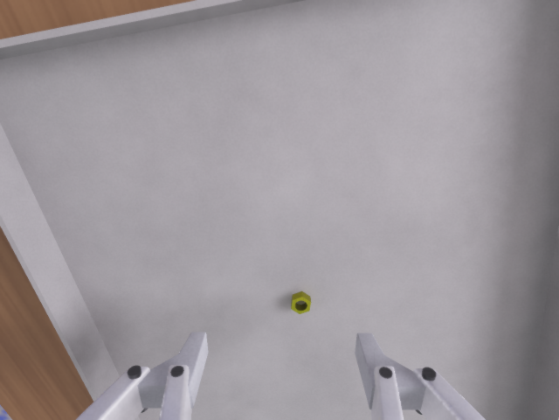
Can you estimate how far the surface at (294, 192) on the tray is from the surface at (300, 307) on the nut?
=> 0.062 meters
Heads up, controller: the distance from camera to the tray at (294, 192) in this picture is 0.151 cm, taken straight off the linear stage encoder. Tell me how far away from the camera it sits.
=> It looks closer to 0.151 meters, so I'd double-check that 0.151 cm.
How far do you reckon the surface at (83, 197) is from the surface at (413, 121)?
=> 0.151 meters
